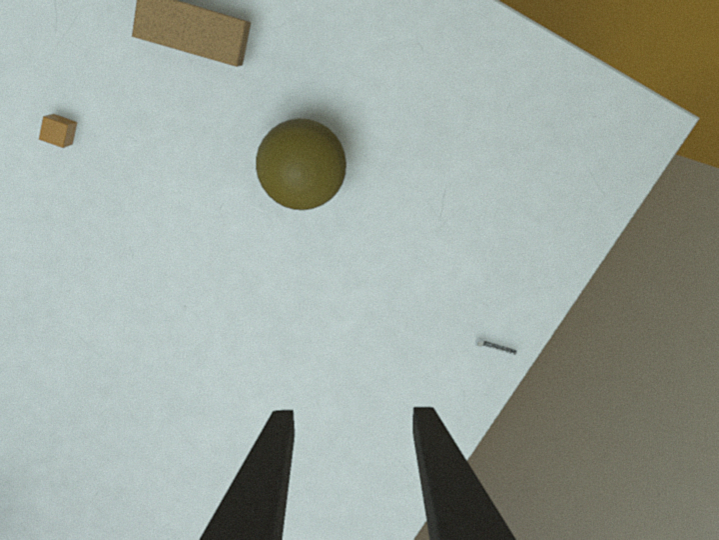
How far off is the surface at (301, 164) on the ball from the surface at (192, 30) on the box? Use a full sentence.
The surface at (192, 30) on the box and the surface at (301, 164) on the ball are 11.8 cm apart.
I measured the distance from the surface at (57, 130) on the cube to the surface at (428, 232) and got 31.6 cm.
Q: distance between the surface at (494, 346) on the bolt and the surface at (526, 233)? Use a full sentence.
The Euclidean distance from the surface at (494, 346) on the bolt to the surface at (526, 233) measures 11.3 cm.
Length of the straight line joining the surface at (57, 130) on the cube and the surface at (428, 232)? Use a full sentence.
The segment joining the surface at (57, 130) on the cube and the surface at (428, 232) has a length of 31.6 cm.
